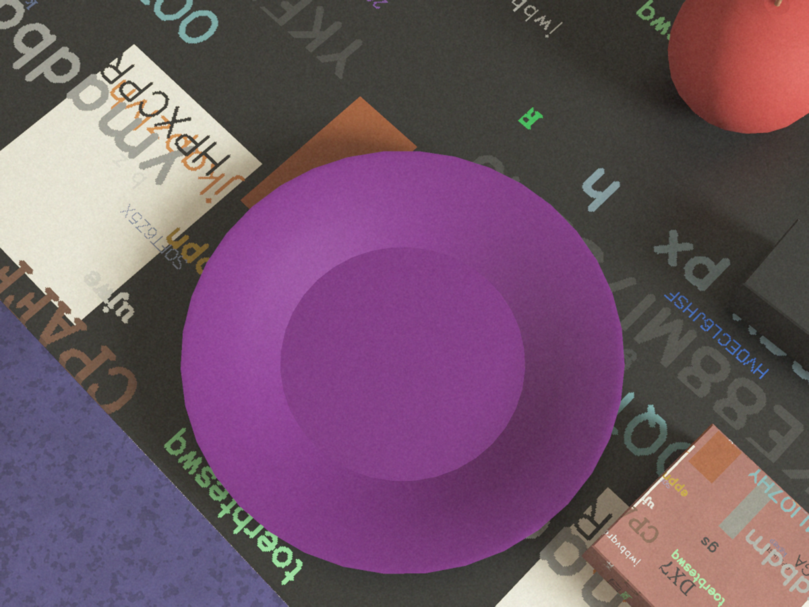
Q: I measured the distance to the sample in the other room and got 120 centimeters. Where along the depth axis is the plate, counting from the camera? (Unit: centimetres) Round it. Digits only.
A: 53
